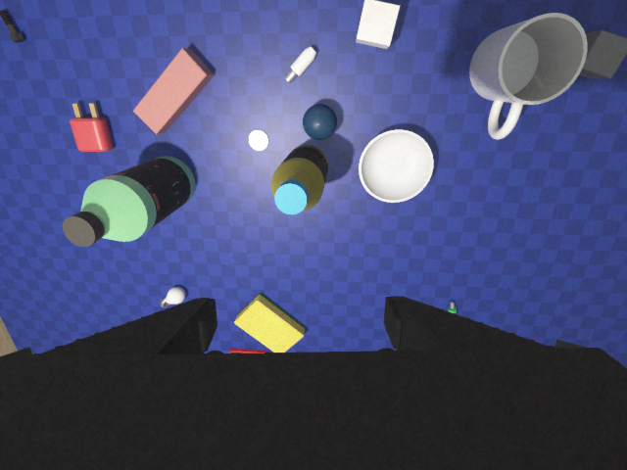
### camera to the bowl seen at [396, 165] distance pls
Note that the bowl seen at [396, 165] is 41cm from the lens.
41cm

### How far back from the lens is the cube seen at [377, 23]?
32.5cm

